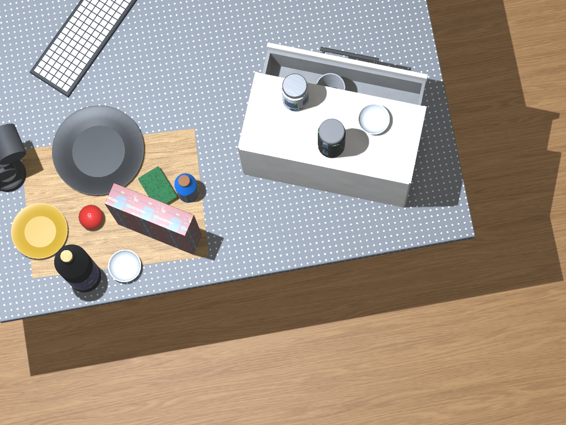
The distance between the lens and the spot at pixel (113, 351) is 4.81 m.
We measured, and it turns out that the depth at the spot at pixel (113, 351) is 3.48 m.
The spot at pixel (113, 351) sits 3.48 m from the camera.
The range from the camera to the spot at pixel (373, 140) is 2.88 m.
